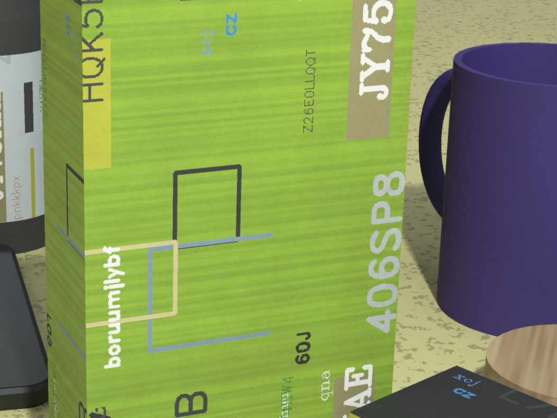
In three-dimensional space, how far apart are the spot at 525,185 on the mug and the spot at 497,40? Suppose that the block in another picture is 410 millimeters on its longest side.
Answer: 552 millimeters
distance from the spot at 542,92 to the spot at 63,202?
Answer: 207 millimeters
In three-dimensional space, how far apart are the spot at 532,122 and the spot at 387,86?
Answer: 146 millimeters
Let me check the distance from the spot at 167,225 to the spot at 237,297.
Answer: 31 millimeters
